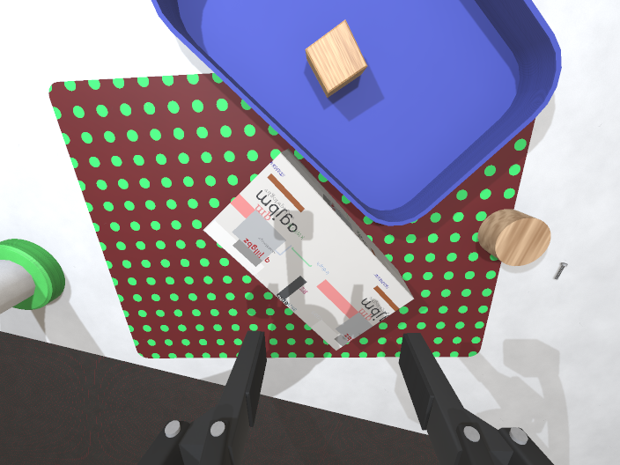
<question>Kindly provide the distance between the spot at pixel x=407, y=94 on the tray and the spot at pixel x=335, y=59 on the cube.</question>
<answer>81 millimetres</answer>
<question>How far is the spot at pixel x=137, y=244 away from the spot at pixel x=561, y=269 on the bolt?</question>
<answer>Straight line: 495 millimetres.</answer>
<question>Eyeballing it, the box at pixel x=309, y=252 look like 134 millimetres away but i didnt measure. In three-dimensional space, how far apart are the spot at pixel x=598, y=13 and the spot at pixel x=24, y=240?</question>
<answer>I'd say 625 millimetres.</answer>
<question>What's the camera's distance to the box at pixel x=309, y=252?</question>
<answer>Approximately 248 millimetres.</answer>
